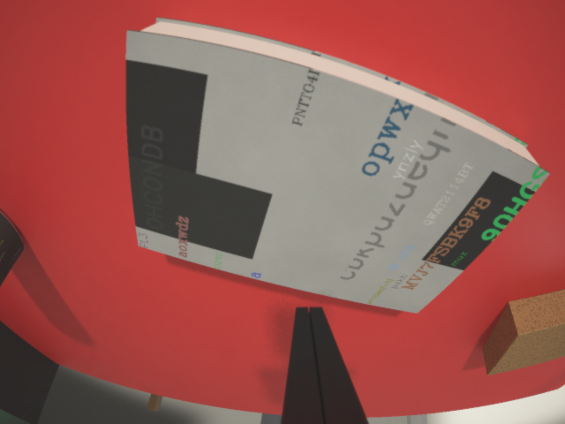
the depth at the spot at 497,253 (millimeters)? 171 mm
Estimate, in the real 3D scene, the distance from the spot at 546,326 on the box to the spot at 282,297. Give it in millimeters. 212 mm
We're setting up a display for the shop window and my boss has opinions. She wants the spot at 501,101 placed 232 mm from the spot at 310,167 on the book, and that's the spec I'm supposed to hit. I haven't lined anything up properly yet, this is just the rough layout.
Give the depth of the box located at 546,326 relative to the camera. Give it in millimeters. 178 mm
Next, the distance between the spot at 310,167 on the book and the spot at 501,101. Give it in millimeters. 89 mm
